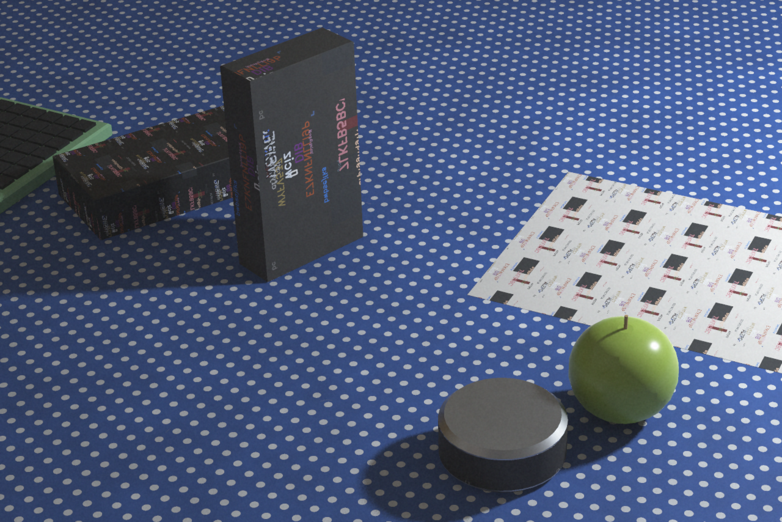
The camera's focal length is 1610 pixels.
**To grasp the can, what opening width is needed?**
~83 mm

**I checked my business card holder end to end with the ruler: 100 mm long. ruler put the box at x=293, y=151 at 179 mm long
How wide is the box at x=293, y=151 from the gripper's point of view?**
~106 mm

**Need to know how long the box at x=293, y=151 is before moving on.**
179 mm

